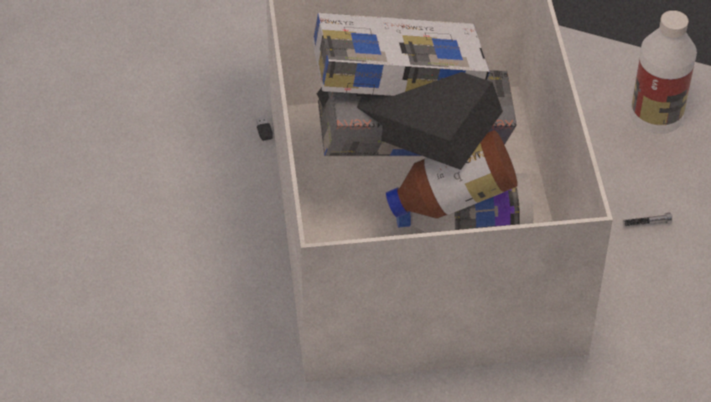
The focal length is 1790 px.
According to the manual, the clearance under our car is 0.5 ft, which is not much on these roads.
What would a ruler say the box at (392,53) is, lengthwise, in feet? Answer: 0.6
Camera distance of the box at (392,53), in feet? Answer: 6.1
